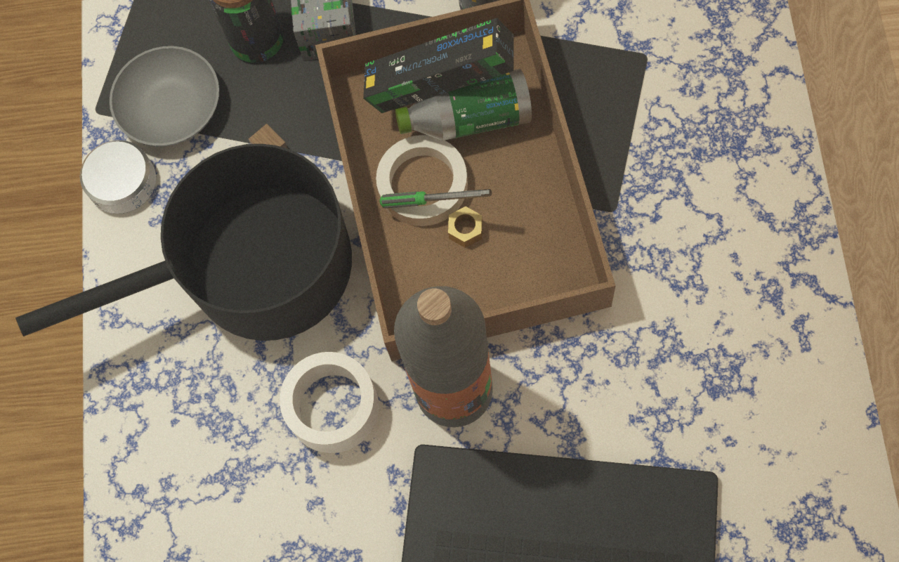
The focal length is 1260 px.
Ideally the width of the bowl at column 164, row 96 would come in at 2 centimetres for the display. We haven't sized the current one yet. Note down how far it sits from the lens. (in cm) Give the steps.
True size ≈ 13.2 cm
Opposite edges: (109, 96), (218, 96)
Size in pixels = 218 - 109 = 109 px
Depth = focal length * true size / size in pixels = 1260 * 13.2 / 109 = 152.6 cm
